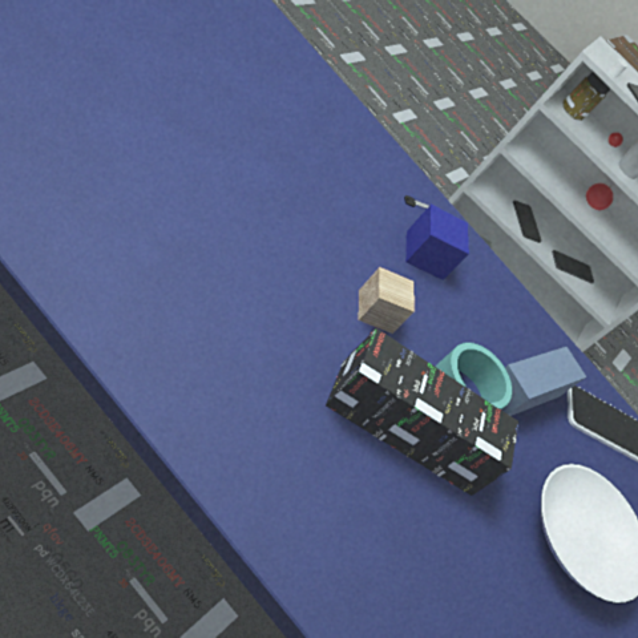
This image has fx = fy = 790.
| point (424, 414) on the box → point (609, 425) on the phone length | 40 cm. |
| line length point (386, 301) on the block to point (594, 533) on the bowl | 39 cm. |
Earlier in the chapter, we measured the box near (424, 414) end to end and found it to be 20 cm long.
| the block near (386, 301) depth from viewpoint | 87 cm. |
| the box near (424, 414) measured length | 20 cm. |
